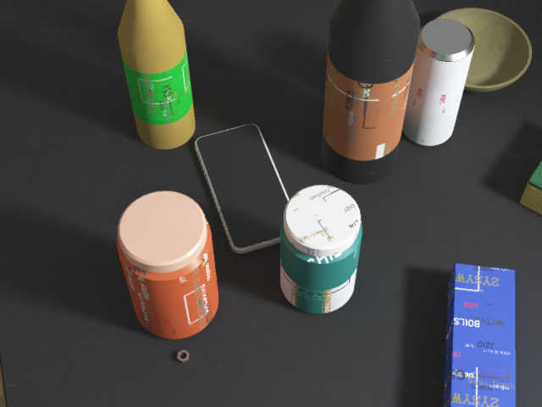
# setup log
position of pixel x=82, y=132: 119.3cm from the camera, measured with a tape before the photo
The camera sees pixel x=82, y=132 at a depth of 119.3cm.
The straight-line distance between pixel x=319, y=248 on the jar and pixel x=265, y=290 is 15.7cm.
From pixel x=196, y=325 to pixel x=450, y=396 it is 28.2cm.
